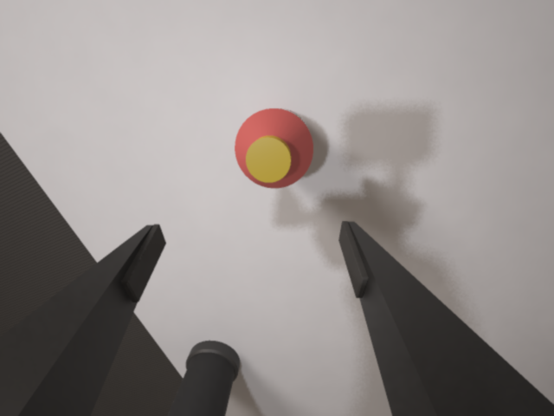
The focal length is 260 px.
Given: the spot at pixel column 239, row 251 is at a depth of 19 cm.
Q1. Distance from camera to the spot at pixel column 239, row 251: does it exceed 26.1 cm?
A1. no

